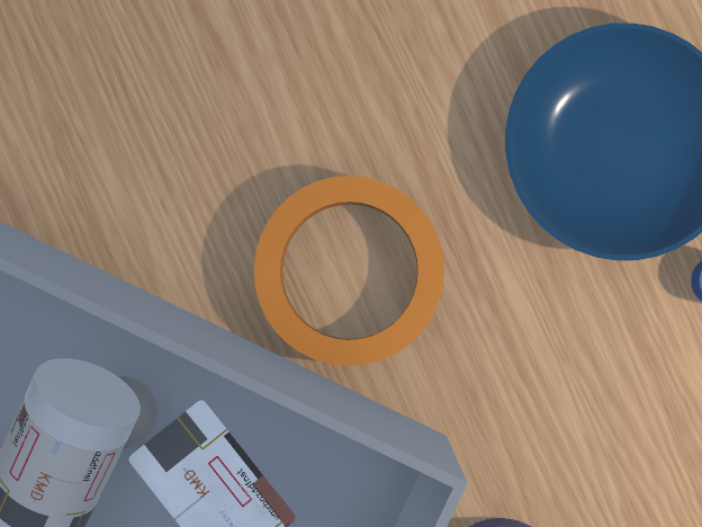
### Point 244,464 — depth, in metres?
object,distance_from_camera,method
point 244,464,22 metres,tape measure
About 0.835 metres, going by the photo. Is 22 metres a typo?

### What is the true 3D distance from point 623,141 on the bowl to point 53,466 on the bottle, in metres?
0.358 metres

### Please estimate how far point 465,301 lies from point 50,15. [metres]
0.287 metres

